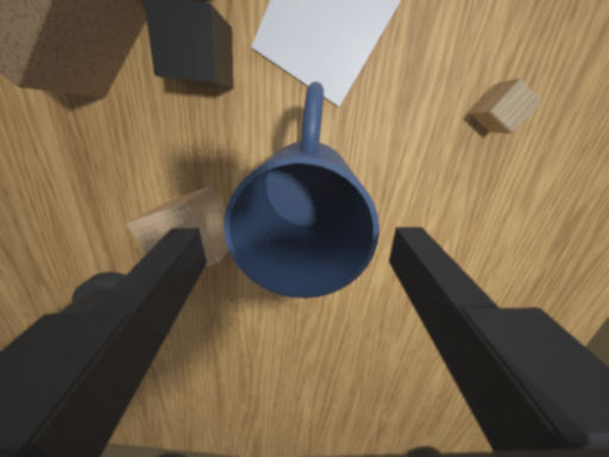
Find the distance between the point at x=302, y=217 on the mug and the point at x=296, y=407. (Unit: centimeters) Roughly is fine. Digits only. 31
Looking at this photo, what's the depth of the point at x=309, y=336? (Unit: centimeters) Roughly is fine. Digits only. 31
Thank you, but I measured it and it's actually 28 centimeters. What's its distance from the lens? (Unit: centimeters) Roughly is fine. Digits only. 28
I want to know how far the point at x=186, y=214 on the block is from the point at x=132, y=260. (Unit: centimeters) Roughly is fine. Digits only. 13
